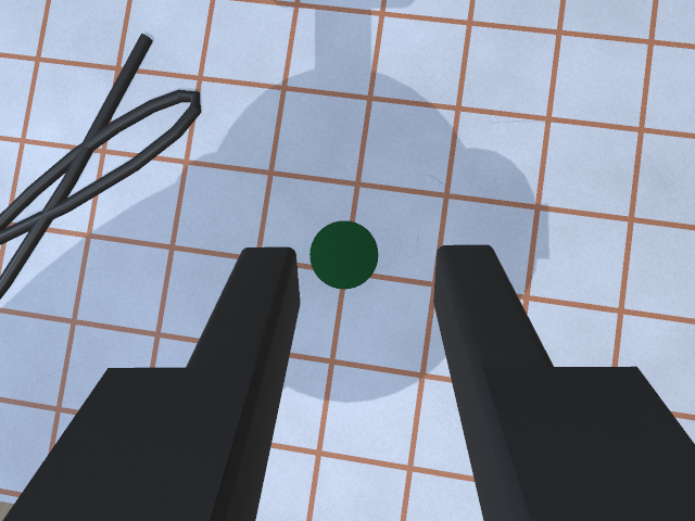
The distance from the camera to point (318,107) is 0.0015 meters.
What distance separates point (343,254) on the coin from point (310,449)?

0.057 meters or so.

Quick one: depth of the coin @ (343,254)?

Roughly 0.142 meters from the viewpoint.

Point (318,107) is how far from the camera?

I think there's been a mix-up: it looks like 0.147 meters, not 0.0015 meters.

